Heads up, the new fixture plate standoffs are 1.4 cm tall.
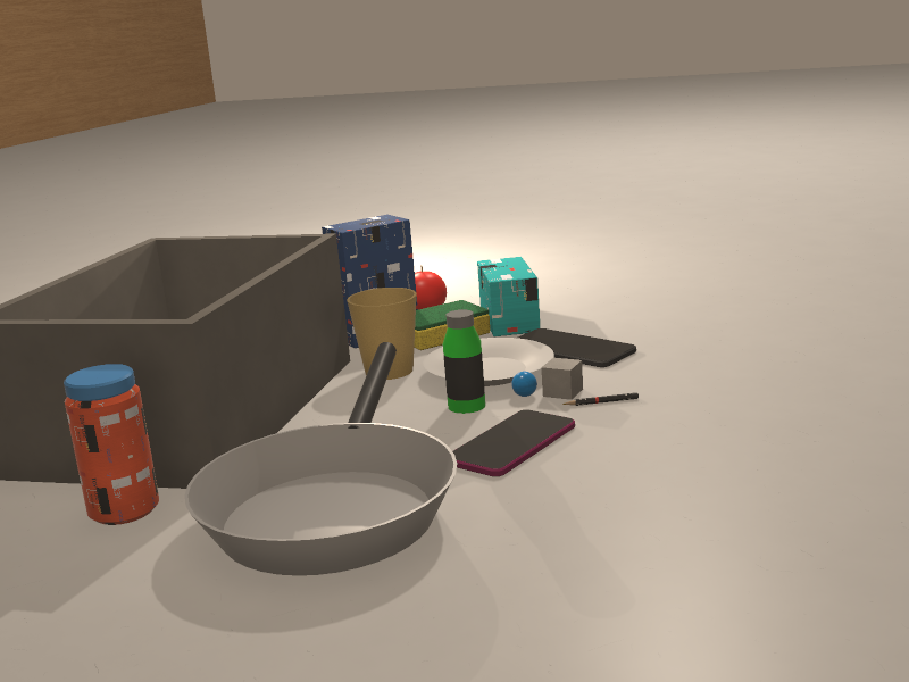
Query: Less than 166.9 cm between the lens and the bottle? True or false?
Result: true
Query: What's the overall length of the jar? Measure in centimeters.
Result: ~14.6 cm
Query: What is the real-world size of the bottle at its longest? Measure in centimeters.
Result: ~11.6 cm
